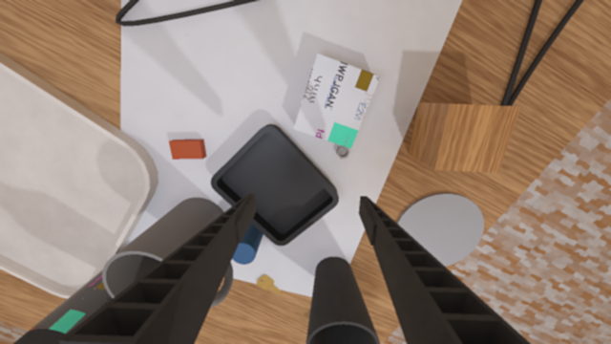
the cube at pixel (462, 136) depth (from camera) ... 18 cm
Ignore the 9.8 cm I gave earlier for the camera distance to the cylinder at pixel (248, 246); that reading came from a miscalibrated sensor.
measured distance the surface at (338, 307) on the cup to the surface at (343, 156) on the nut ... 14.8 cm
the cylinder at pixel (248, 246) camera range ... 23.3 cm
